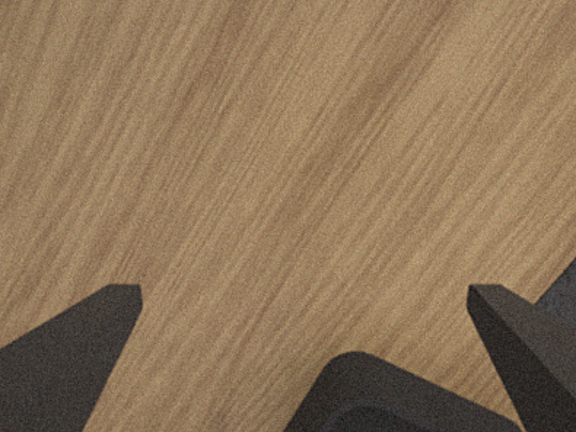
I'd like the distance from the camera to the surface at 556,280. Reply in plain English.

186mm or so.

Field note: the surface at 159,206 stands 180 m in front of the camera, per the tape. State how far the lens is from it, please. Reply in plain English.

I think there's been a mix-up: it looks like 180mm, not 180 m.

